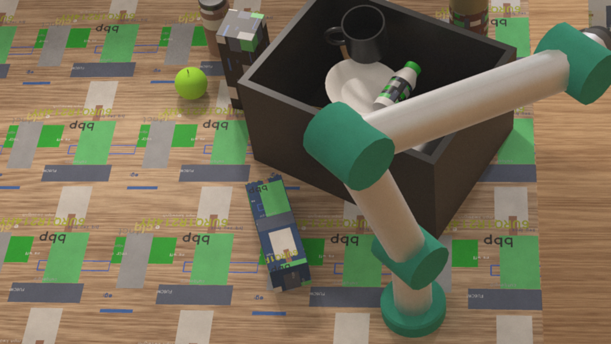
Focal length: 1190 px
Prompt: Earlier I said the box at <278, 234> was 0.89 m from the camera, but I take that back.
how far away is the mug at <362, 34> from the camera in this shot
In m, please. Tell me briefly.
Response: The camera sees the mug at <362, 34> at a depth of 2.24 m.

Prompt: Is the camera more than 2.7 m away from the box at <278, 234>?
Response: No

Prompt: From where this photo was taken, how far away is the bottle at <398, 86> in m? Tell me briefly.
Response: The bottle at <398, 86> sits 2.14 m from the camera.

